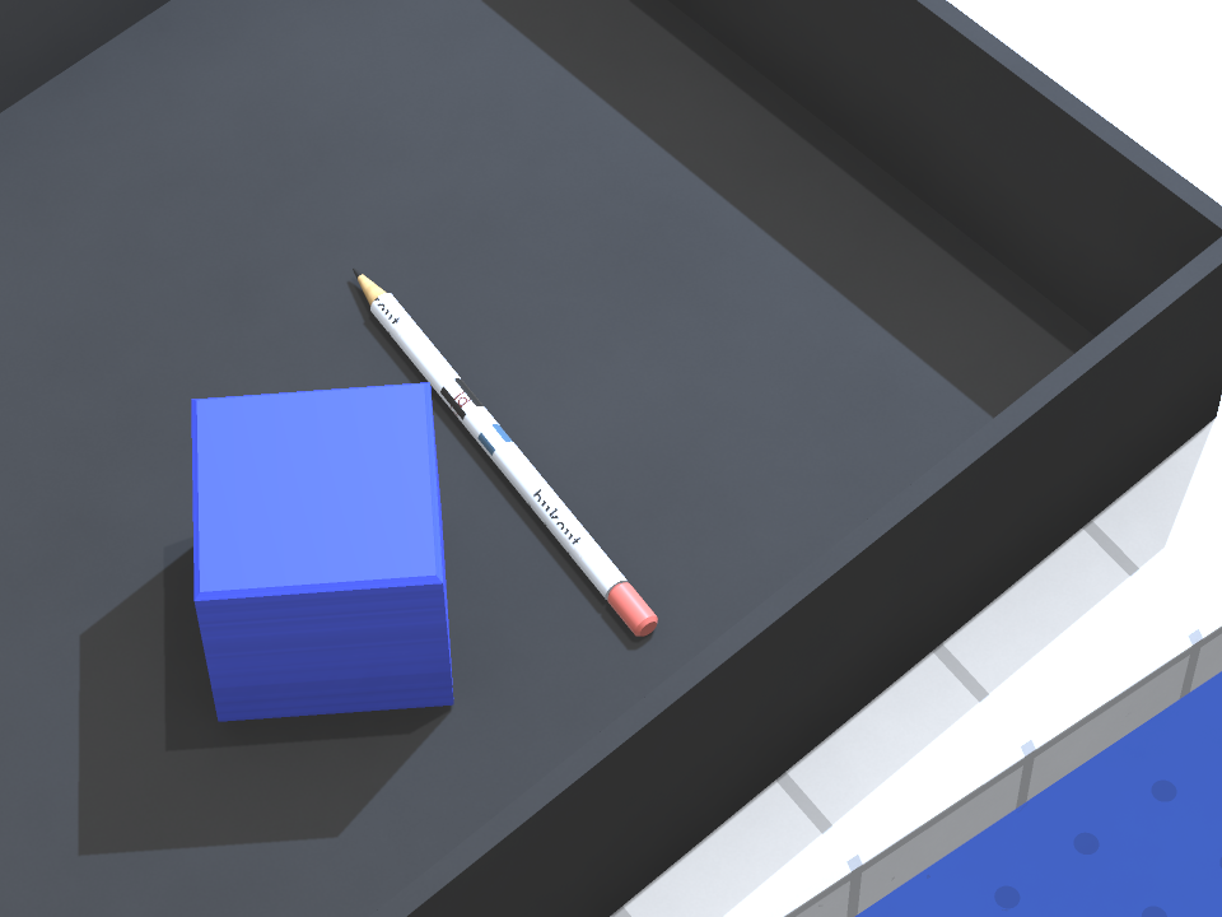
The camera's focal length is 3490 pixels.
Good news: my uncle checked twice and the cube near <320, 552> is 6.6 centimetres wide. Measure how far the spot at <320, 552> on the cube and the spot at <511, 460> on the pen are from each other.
Around 10.2 centimetres
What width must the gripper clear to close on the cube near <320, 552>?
6.6 centimetres
